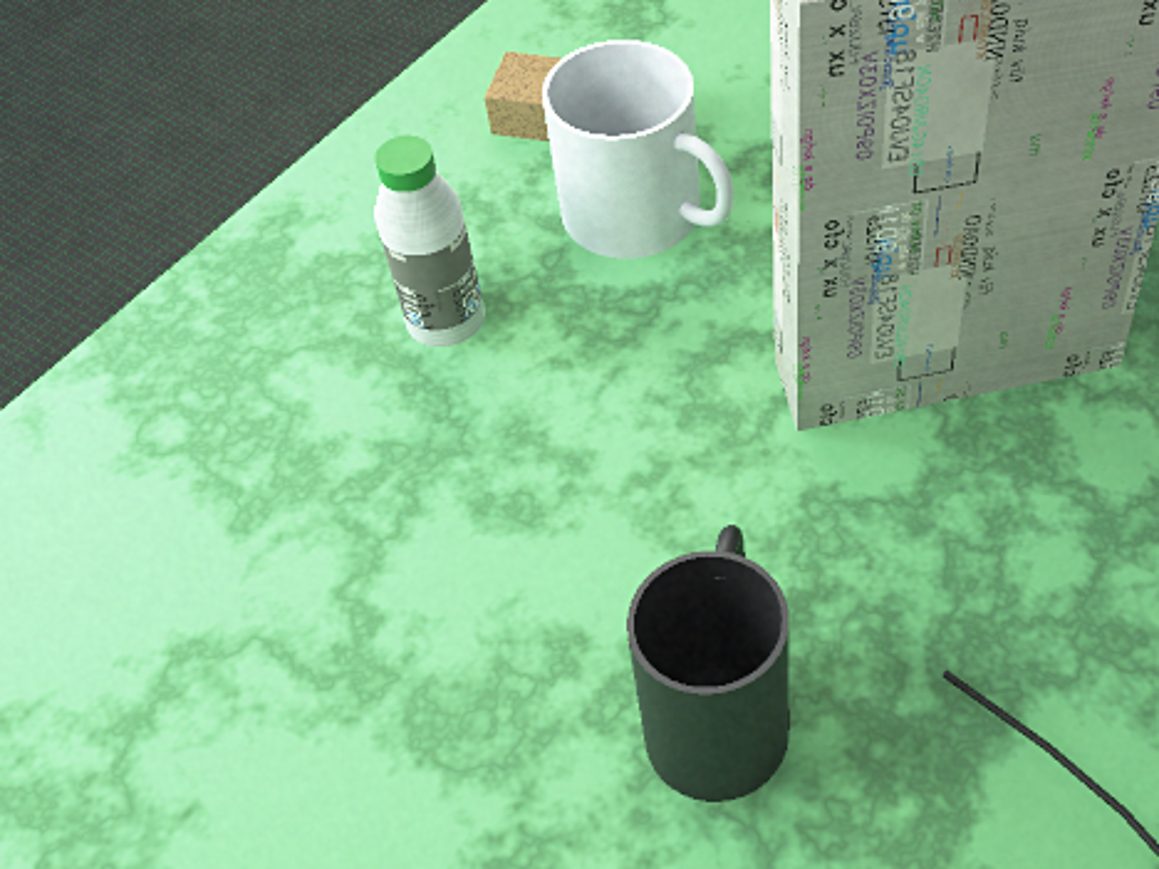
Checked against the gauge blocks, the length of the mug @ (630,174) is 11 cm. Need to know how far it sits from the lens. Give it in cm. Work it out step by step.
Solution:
Actual span = 11.0 cm (as stated)
Edge pixels: (587, 48), (666, 249)
Apparent span = sqrt((666 - 587)**2 + (249 - 48)**2) = 216 px
Focal length ~ 1540 px
Depth = focal length * actual span / apparent span = 1540 * 11.0 / 216 = 78.4 cm
